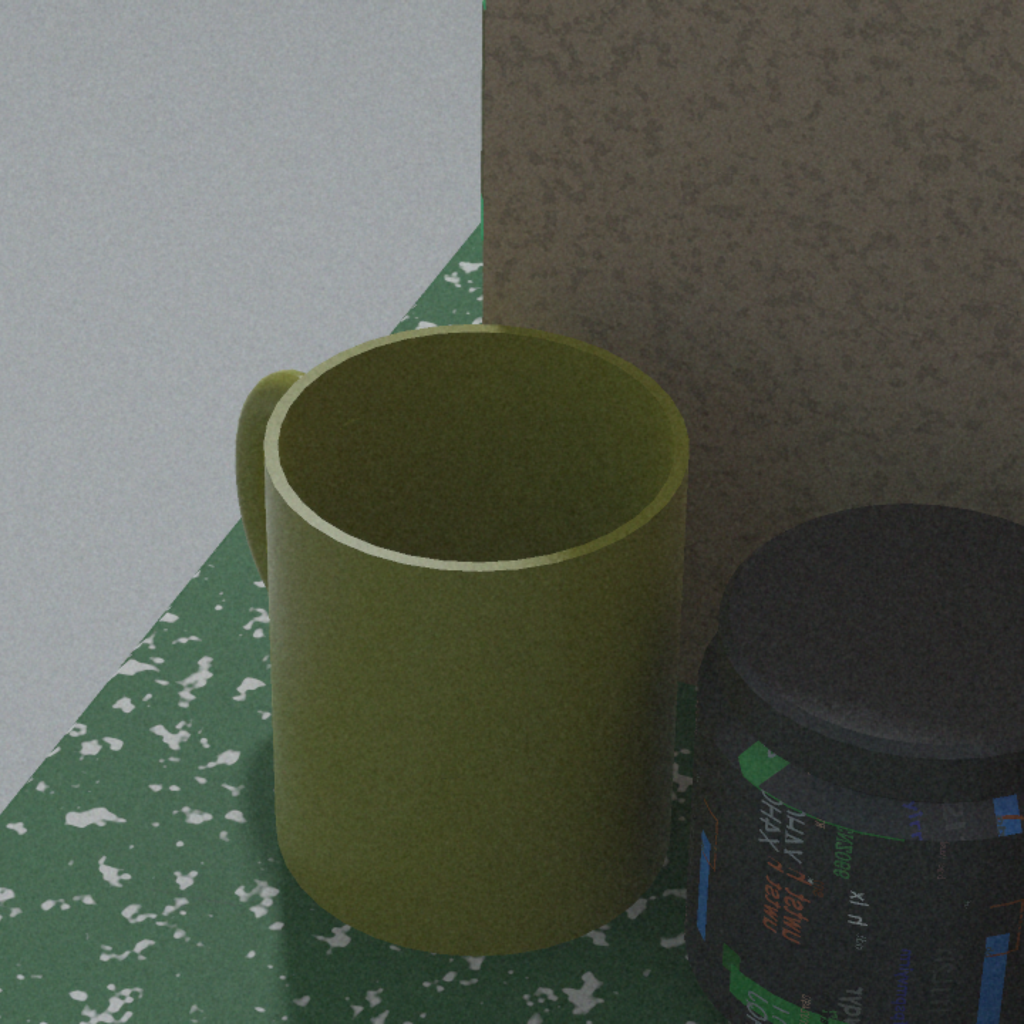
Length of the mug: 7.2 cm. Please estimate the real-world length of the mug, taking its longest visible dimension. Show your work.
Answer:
Actual size ~ 7.2 cm (as stated)
No estimate is needed, so the answer is 7.2 cm.
